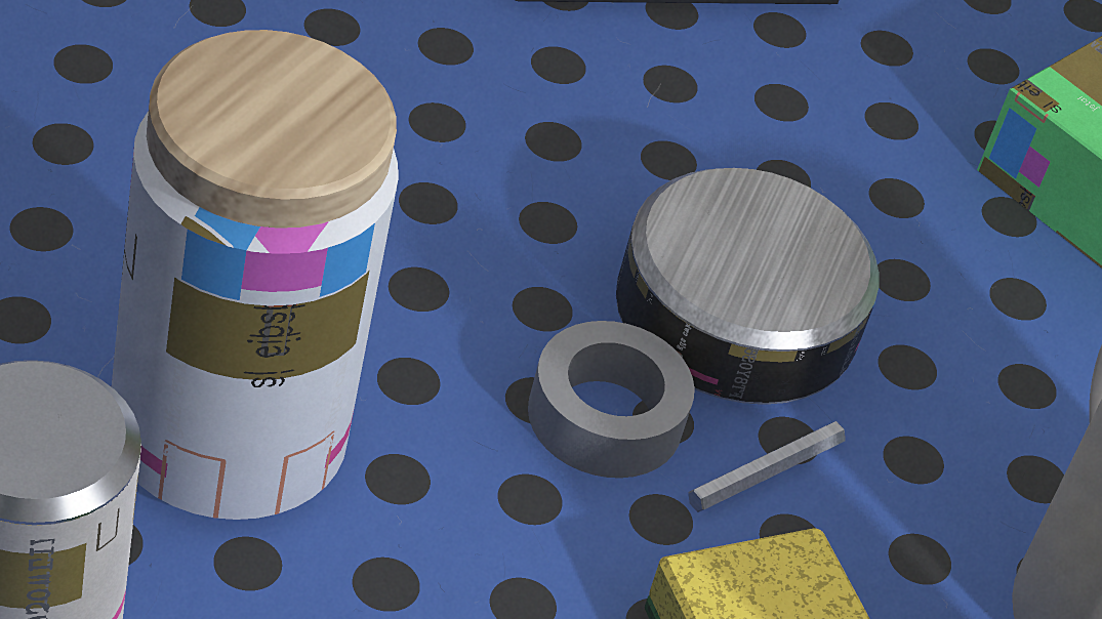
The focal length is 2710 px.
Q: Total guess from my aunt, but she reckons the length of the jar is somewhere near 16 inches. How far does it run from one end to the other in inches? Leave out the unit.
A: 6
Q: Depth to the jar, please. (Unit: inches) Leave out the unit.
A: 29.4
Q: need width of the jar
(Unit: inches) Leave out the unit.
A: 2.9
